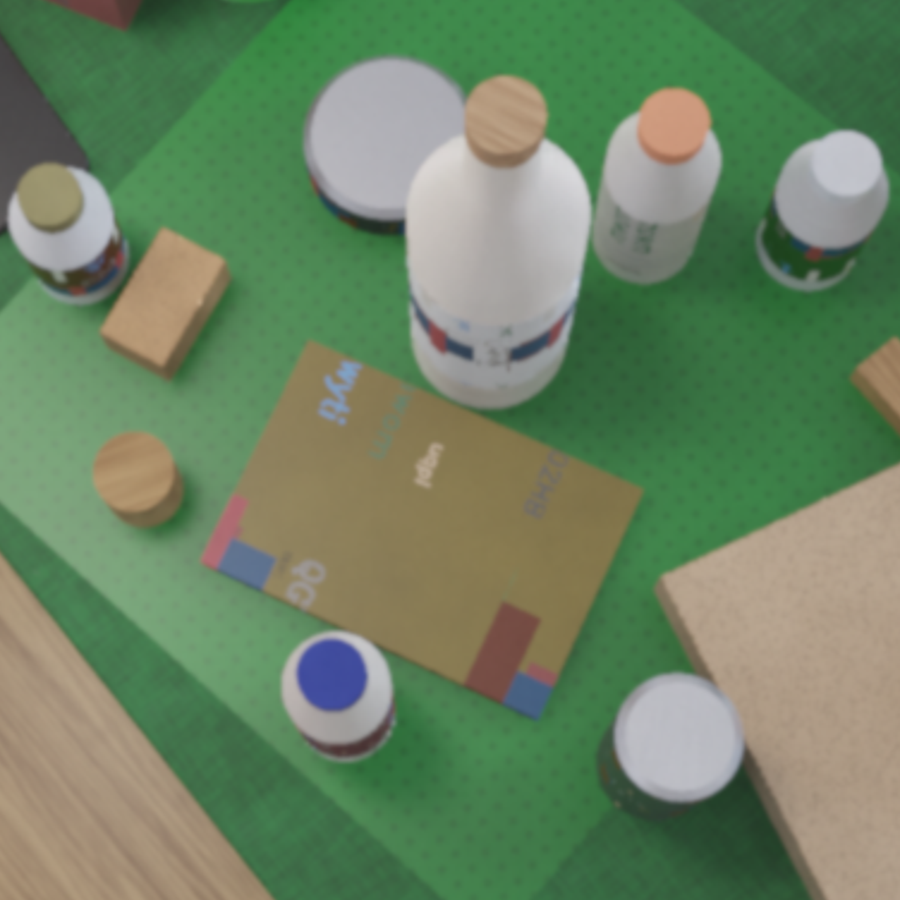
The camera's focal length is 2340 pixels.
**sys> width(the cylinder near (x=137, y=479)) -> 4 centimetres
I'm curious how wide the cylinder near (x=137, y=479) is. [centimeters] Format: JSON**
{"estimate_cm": 4}

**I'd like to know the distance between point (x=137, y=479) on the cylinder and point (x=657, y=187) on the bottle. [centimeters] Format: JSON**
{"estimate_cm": 31}

